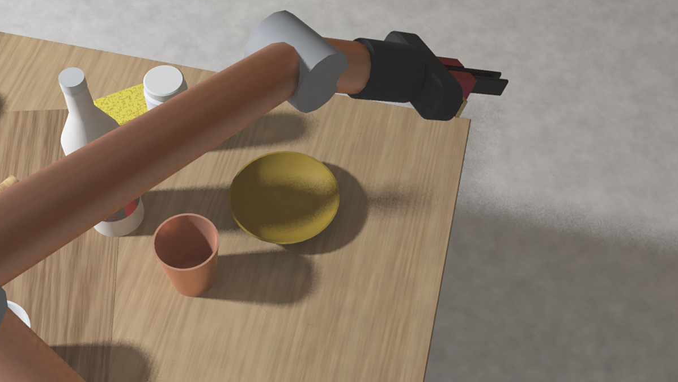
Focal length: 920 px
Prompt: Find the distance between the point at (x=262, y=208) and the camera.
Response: 1339 millimeters.

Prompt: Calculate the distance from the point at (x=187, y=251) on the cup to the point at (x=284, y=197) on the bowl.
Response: Somewhere around 166 millimeters.

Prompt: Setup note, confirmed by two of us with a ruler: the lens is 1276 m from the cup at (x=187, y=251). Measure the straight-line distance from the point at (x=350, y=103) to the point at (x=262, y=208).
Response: Close to 238 millimeters.

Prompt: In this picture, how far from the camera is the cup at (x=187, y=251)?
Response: Roughly 1276 millimeters. The 1276 m figure must have the wrong number or unit.

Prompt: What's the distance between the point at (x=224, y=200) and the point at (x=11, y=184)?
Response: Around 305 millimeters.

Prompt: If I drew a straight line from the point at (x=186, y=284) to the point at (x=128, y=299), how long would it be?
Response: 98 millimeters or so.

